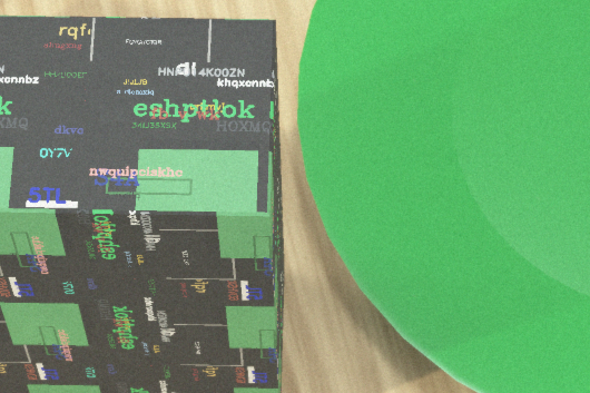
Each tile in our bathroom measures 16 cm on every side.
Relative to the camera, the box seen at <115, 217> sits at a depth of 59 cm.
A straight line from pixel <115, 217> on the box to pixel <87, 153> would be 2 cm long.
